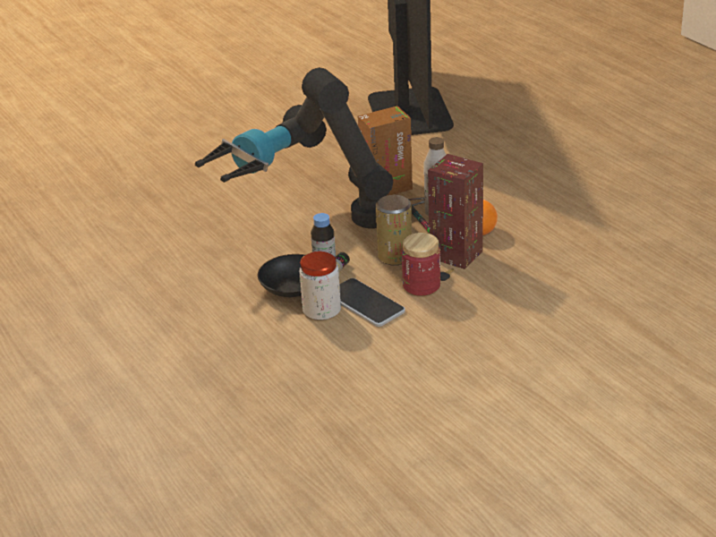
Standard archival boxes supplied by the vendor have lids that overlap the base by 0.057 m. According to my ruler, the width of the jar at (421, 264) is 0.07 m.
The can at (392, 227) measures 0.07 m across.
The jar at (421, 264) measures 0.07 m across.
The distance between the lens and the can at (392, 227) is 2.52 m.
